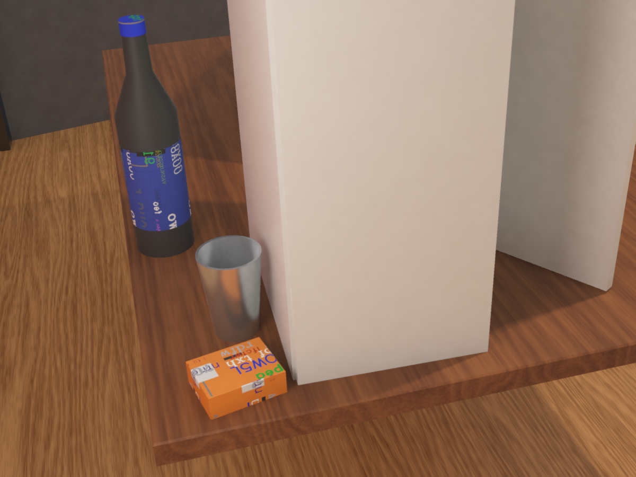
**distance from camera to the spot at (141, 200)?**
roughly 1046 mm

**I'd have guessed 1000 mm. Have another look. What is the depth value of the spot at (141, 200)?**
roughly 1046 mm

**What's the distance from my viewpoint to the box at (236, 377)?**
roughly 830 mm

